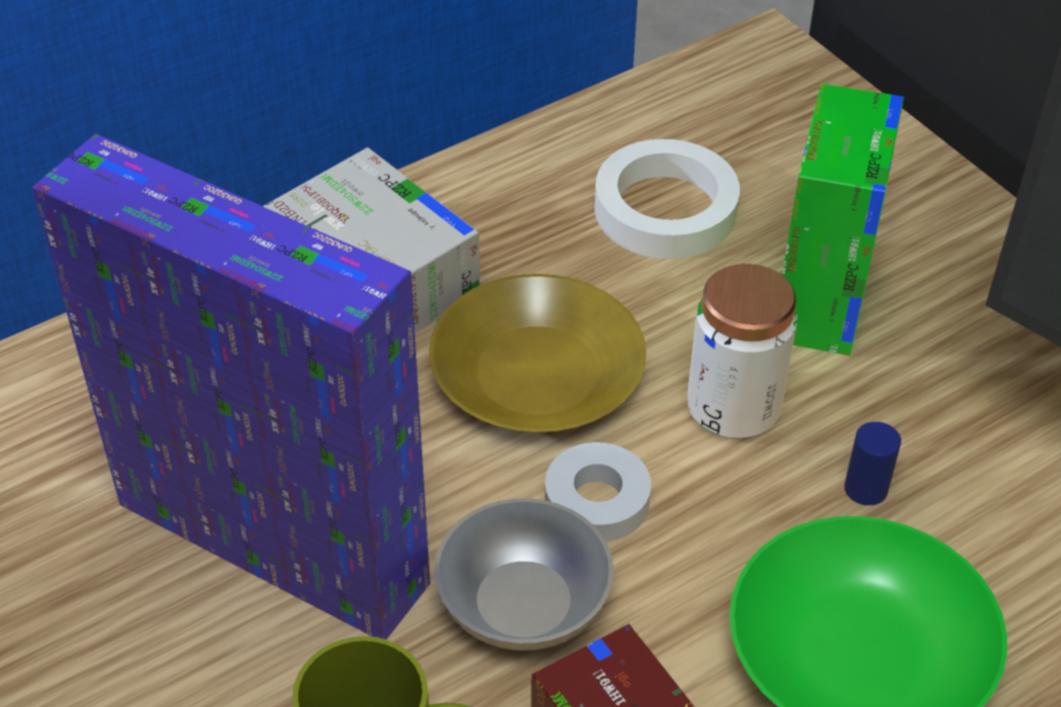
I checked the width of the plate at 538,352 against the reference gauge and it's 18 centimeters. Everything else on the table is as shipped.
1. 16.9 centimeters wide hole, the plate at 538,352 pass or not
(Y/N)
N
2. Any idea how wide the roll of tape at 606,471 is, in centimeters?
8.7 centimeters
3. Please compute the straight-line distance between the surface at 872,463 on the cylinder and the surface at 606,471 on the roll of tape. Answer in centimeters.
20.7 centimeters
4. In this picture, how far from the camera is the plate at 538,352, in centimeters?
148.7 centimeters
